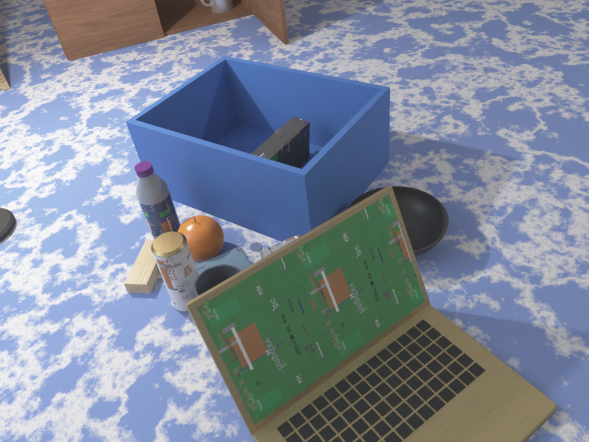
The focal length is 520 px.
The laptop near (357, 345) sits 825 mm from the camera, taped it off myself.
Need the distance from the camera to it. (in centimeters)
82.5 cm
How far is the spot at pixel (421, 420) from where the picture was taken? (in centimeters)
~73.9 cm
